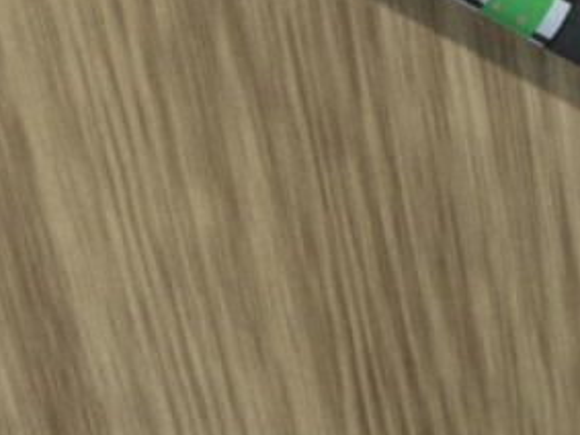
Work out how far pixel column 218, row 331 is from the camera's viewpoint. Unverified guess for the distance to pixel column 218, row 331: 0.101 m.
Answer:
0.316 m
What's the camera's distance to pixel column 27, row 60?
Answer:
0.299 m
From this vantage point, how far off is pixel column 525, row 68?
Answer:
0.296 m
